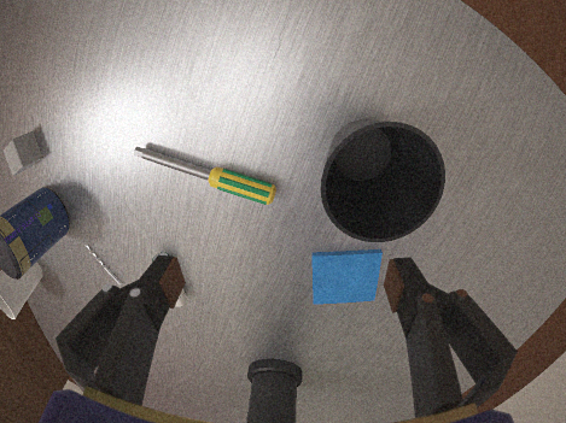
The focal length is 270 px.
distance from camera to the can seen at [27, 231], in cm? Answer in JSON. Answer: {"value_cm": 21.3}
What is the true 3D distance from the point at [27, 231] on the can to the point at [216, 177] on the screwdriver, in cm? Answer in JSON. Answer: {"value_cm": 24.3}
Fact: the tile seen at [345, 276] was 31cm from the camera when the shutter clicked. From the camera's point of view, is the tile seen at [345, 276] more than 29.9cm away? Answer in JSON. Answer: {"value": true}
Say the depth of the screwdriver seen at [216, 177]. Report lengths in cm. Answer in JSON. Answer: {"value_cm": 24.8}
